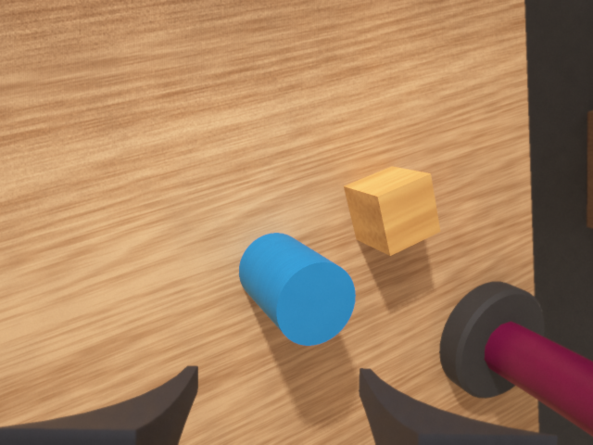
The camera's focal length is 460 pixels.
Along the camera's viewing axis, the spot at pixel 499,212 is 34.7 cm out.
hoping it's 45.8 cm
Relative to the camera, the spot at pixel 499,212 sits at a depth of 34.7 cm.
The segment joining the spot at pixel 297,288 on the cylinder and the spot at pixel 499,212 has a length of 20.1 cm.
